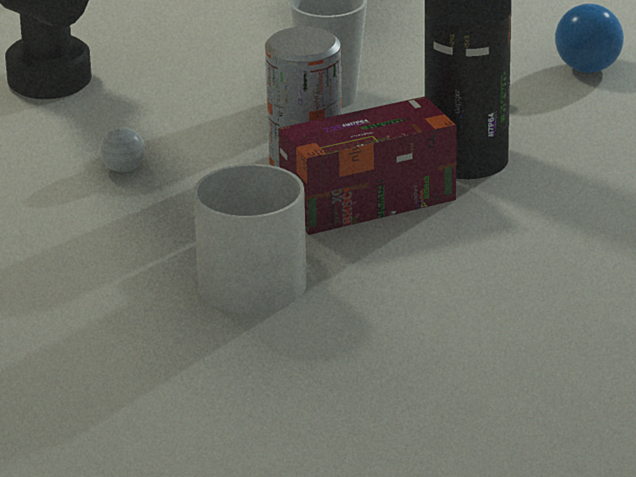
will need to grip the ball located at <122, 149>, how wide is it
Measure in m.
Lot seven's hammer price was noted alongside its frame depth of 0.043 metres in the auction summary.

0.04

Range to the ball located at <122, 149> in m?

2.21

